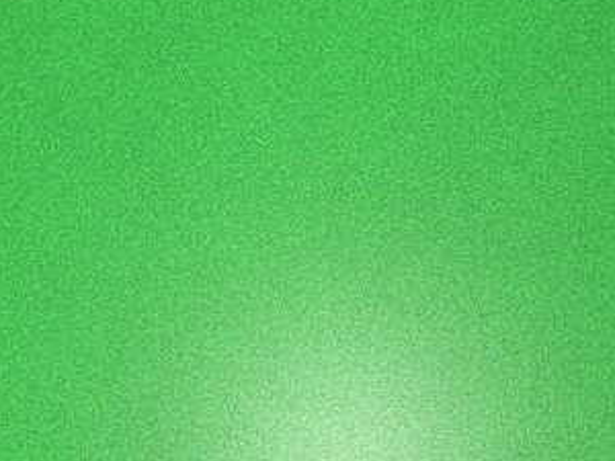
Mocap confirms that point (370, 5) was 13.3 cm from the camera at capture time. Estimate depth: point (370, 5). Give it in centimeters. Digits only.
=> 13.3
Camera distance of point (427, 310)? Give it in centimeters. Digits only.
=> 12.7
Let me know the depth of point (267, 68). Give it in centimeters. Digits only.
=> 13.2
